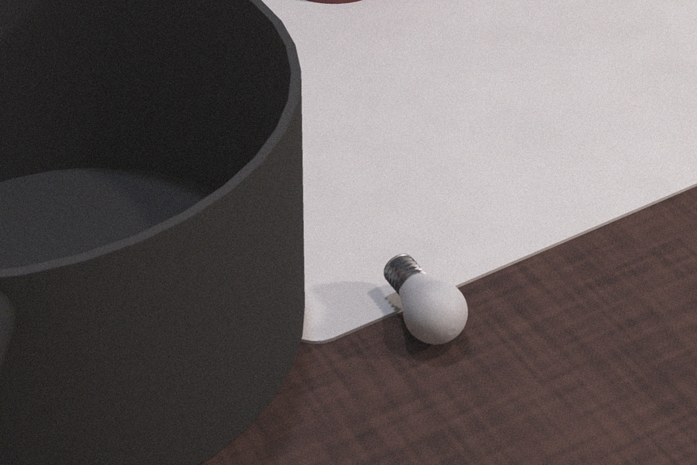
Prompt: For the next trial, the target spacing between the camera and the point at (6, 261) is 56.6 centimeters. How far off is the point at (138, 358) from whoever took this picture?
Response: 33.9 centimeters

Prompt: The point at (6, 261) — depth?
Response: 44.7 centimeters

